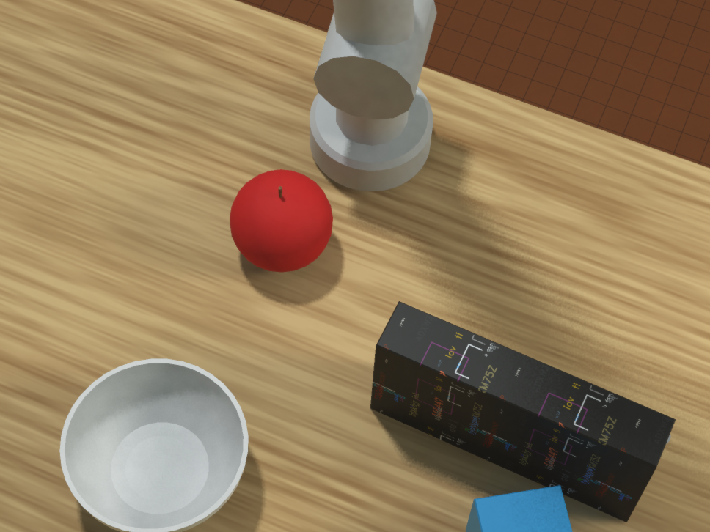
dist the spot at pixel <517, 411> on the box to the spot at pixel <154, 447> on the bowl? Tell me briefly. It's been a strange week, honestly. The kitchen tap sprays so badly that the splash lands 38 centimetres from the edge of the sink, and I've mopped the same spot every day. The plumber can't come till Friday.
Straight line: 23.7 centimetres.
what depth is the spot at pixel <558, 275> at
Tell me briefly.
Looks like 104.4 centimetres.
